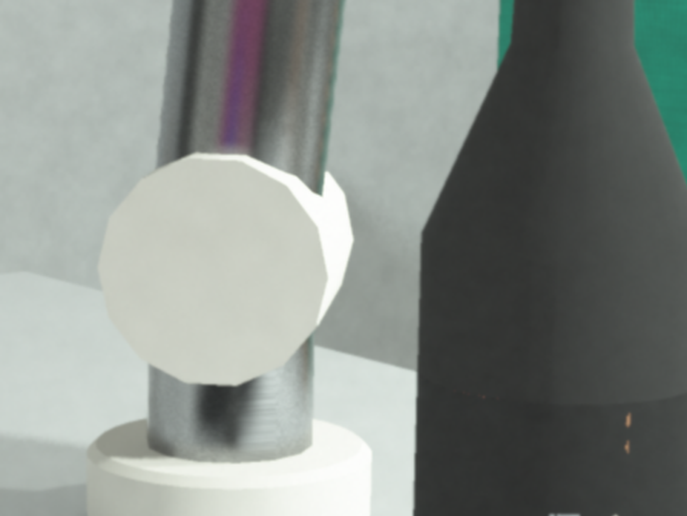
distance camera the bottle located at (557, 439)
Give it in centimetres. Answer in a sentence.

The bottle located at (557, 439) is at a depth of 54.3cm.

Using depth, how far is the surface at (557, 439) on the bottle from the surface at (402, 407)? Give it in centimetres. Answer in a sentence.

In the real scene, the surface at (557, 439) on the bottle and the surface at (402, 407) are separated by 65cm, point to point.

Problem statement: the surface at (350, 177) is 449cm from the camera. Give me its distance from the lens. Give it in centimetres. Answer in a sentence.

The camera sees the surface at (350, 177) at a depth of 449cm.

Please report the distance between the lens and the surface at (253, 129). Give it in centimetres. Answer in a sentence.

The camera depth at the surface at (253, 129) is 90.5cm.

